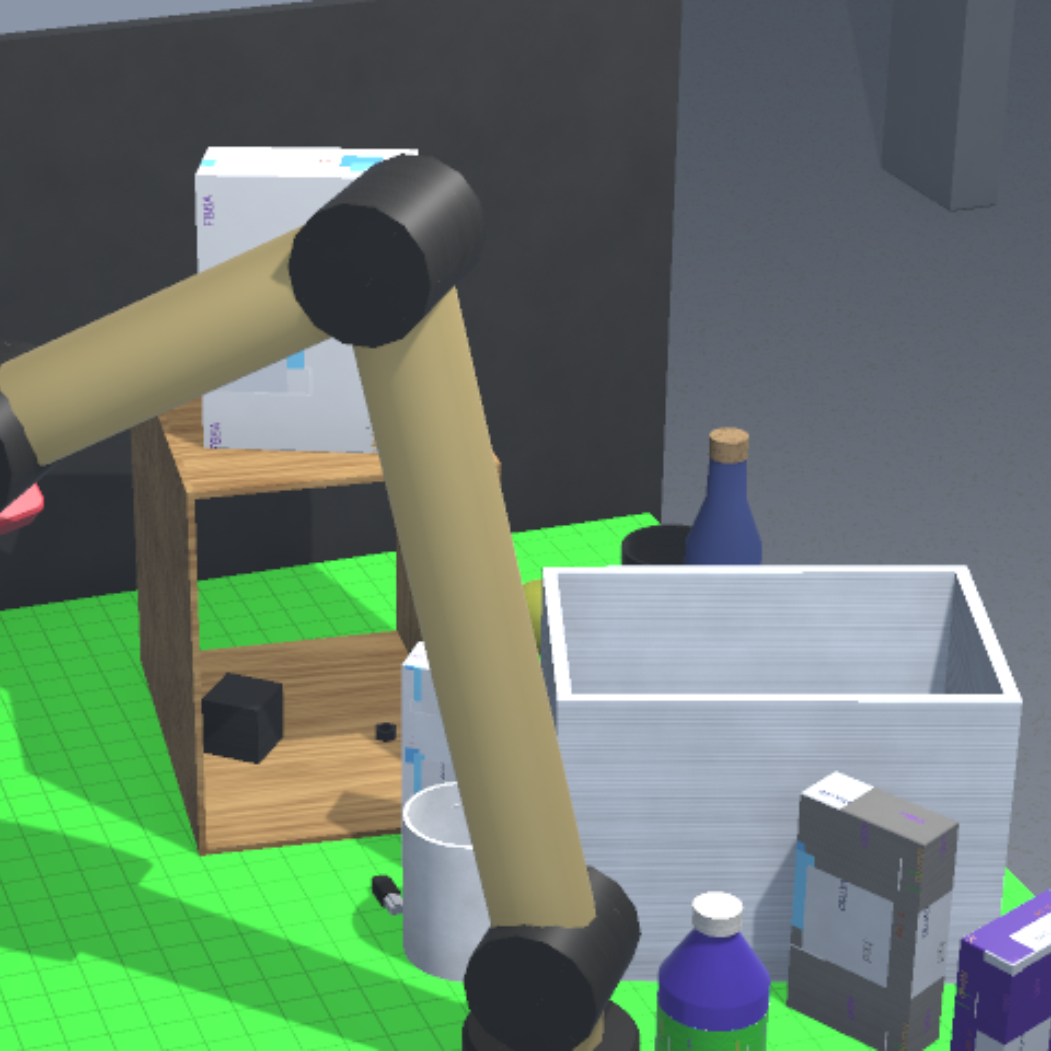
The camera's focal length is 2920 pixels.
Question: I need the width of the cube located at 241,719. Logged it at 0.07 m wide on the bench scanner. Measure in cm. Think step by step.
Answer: Real size ≈ 7.0 cm, as given
There's nothing to calculate: the width is 7.0 cm.
